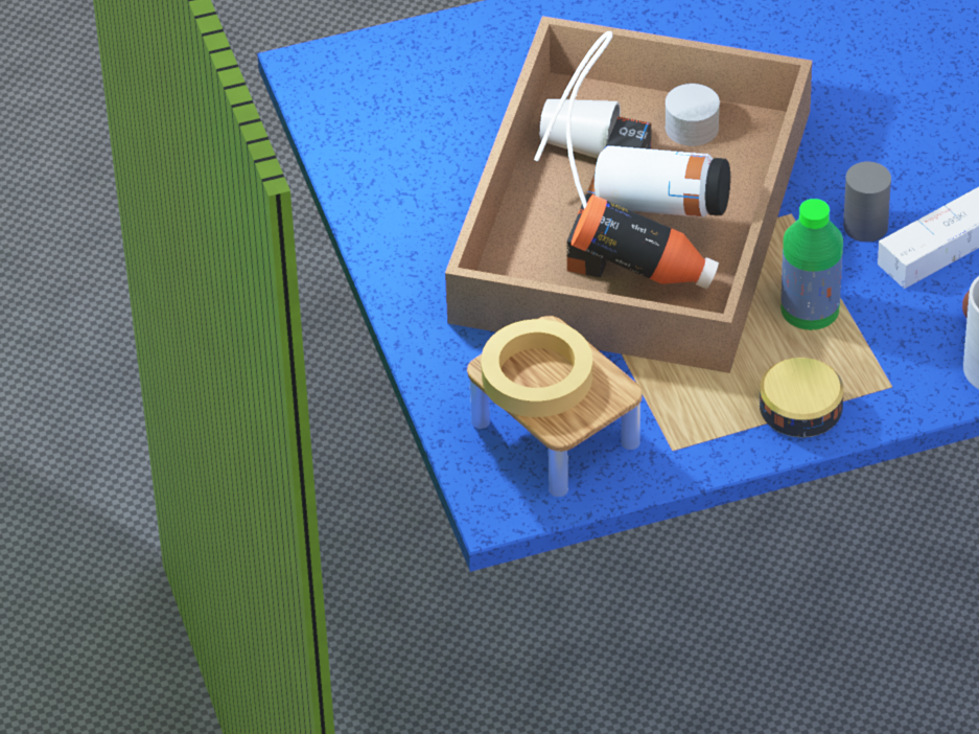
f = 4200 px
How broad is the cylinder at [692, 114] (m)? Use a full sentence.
The cylinder at [692, 114] has a width of 0.06 m.
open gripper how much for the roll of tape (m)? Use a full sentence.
Edge to edge, the roll of tape spans 0.11 m.
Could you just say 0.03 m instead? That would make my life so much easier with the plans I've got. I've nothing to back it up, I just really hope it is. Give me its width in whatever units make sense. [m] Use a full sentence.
The roll of tape has a width of 0.11 m.
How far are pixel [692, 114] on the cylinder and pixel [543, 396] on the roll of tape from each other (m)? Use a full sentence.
The vector from pixel [692, 114] on the cylinder to pixel [543, 396] on the roll of tape has a length of 0.49 m.
